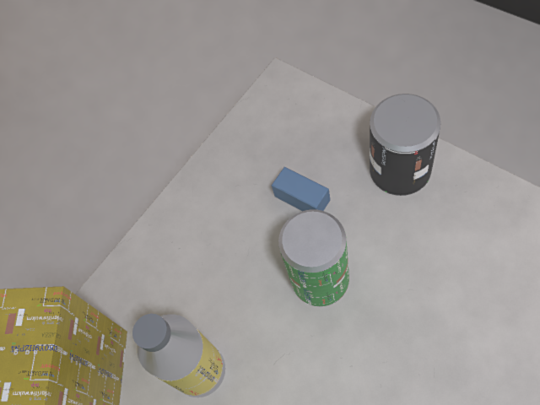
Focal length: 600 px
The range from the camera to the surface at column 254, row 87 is 82.6 cm.
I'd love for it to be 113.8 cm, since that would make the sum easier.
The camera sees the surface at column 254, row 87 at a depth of 82.6 cm.
